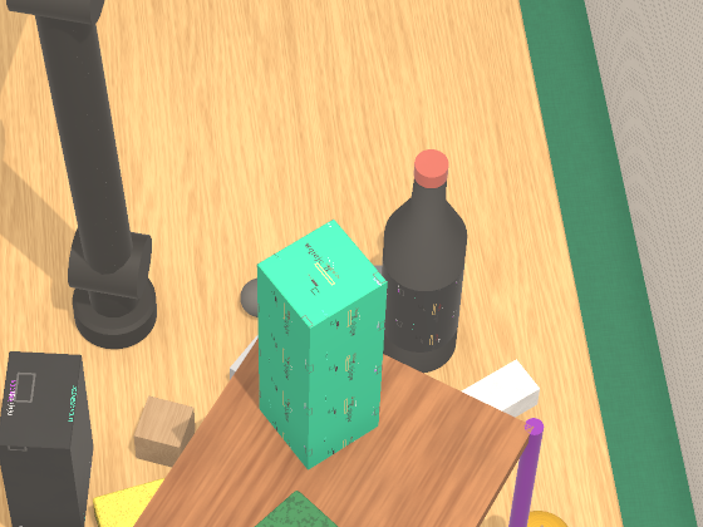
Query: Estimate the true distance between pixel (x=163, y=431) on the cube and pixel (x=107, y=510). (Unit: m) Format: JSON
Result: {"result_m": 0.09}
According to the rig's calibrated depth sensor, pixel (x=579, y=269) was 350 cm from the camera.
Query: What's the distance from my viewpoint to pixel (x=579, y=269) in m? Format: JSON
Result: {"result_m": 3.5}
